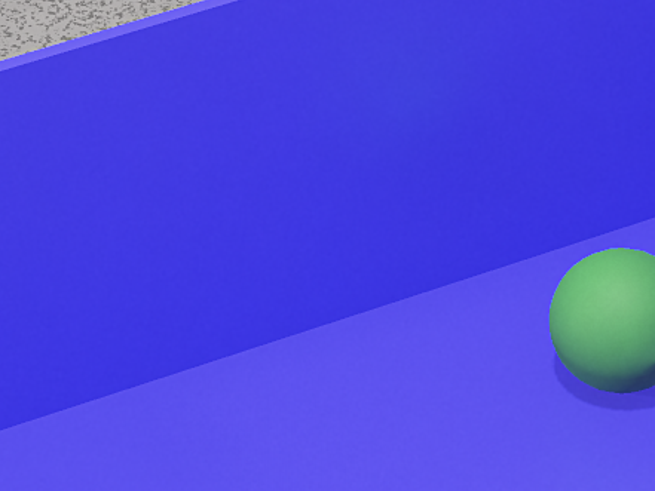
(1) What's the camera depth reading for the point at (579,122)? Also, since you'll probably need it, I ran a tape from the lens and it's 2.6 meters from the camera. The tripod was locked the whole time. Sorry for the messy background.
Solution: 2.6 meters.
